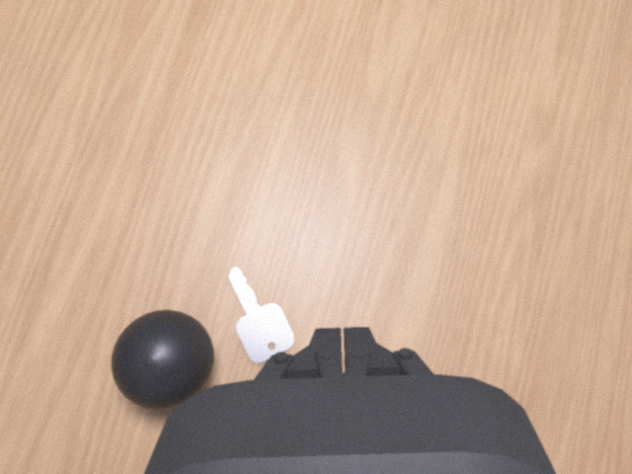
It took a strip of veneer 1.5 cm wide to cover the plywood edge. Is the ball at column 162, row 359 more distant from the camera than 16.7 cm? yes
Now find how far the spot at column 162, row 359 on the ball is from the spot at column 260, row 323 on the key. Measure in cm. About 5.5 cm apart.
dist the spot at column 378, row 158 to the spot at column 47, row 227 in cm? About 17.1 cm, straight-line.
